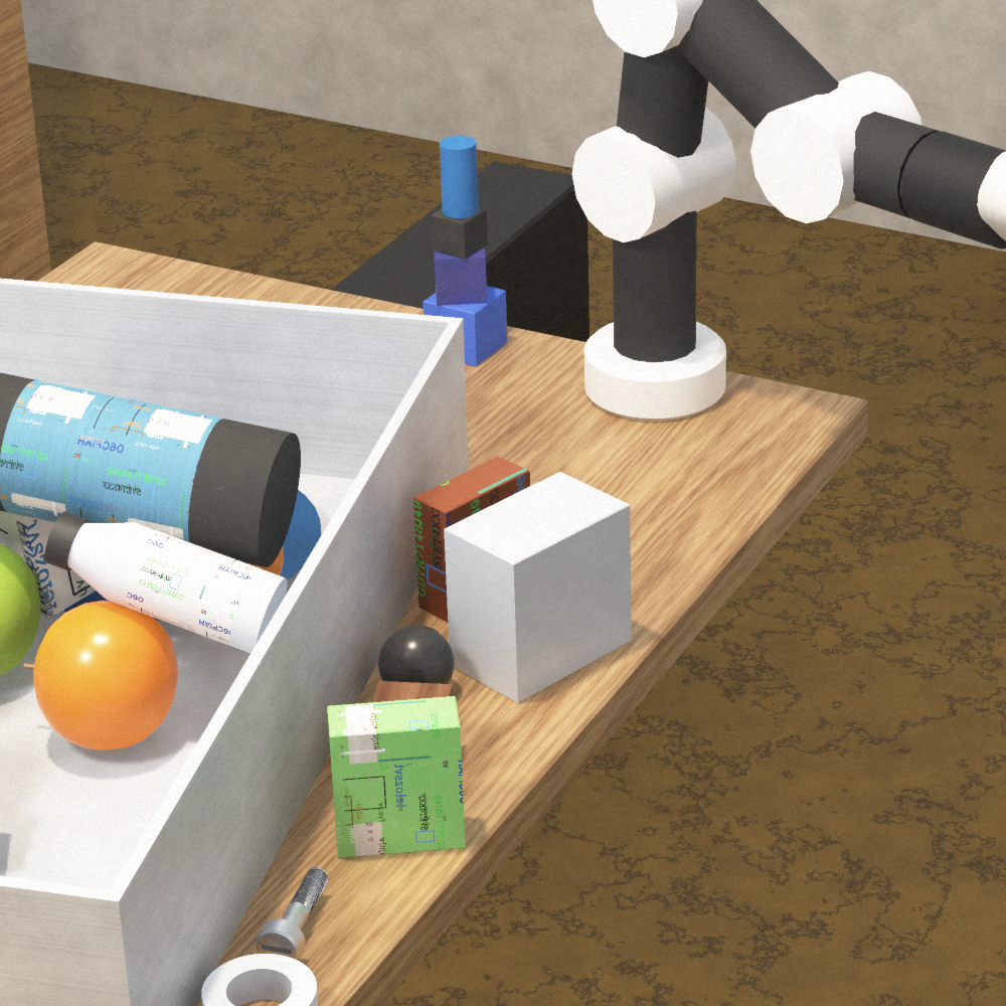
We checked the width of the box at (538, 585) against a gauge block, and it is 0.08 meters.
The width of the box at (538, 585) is 0.08 meters.
